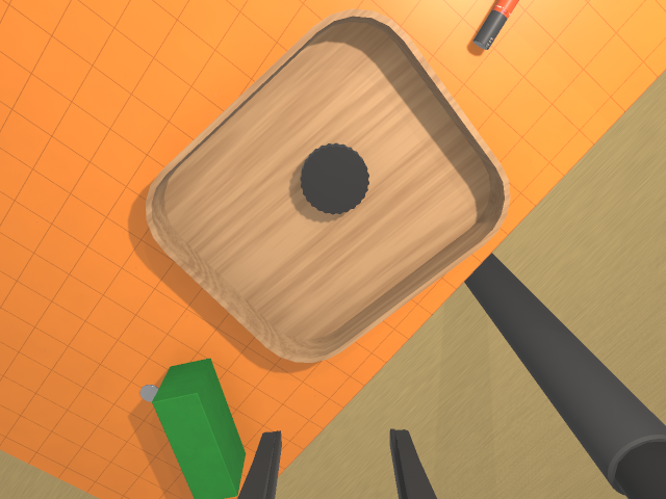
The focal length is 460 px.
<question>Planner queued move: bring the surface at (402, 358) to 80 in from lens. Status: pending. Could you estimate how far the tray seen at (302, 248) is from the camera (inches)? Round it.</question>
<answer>17 in.</answer>
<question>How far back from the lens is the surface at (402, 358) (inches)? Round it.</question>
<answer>49 in.</answer>
